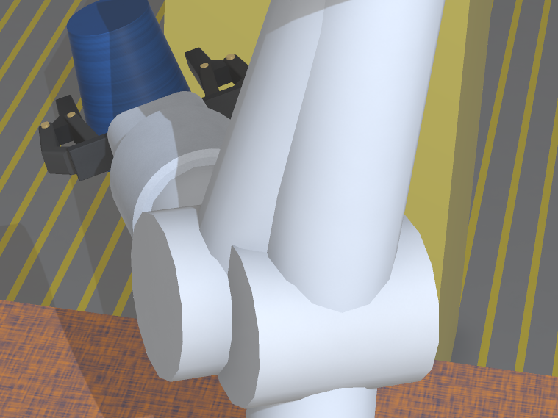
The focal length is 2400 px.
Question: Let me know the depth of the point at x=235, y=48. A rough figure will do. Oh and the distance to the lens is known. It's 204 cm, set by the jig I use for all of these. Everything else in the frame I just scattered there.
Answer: 204 cm

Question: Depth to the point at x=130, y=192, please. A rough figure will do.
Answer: 117 cm

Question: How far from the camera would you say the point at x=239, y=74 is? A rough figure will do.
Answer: 128 cm

